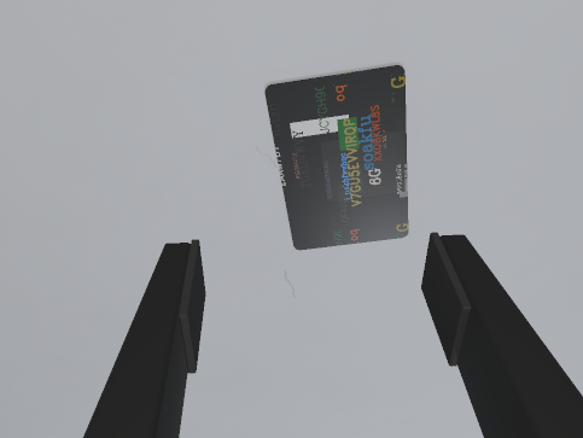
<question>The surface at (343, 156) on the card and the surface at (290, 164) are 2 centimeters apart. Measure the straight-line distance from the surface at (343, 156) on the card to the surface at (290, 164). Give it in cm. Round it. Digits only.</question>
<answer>2</answer>
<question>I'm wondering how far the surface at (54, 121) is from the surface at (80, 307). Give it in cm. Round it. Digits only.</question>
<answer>10</answer>
